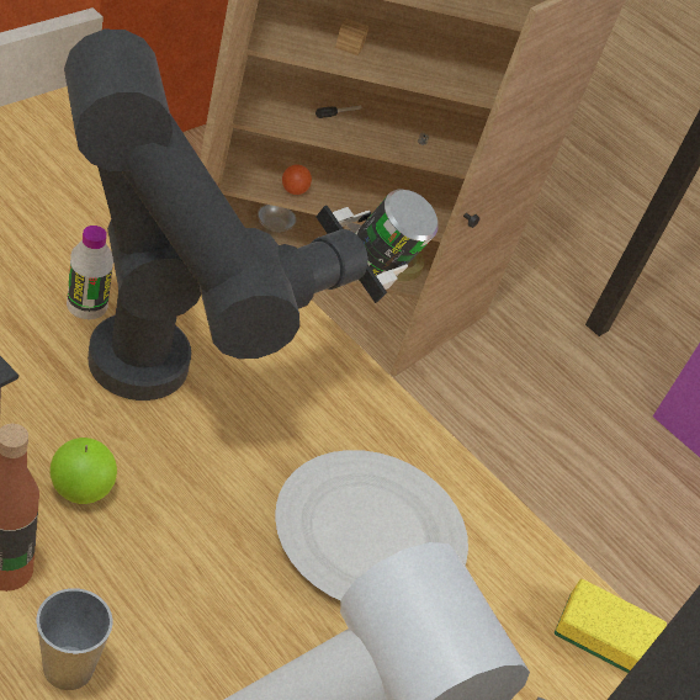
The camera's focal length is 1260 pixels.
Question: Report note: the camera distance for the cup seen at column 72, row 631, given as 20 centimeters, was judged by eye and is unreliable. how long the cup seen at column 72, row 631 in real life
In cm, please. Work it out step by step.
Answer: Distance from the camera ≈ 129.6 cm
Edges: (74, 588), (74, 689)
Apparent size = 689 - 588 = 101 px
True size = distance from the camera · apparent size / focal length = 129.6 · 101 / 1260 = 10.4 cm
